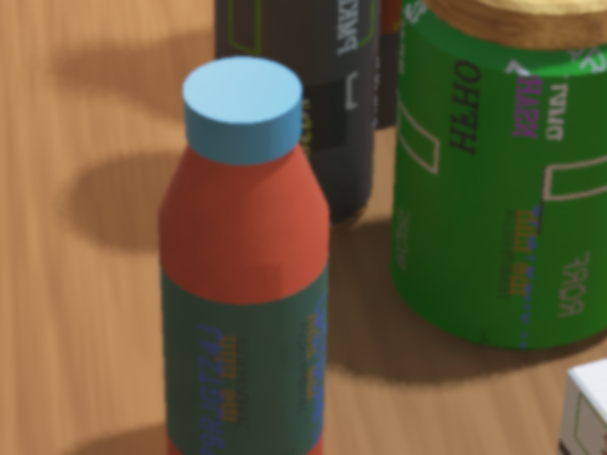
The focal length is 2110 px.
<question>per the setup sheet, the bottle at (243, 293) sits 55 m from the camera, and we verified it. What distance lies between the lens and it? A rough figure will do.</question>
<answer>It looks closer to 55 cm, so I'd double-check that 55 m.</answer>
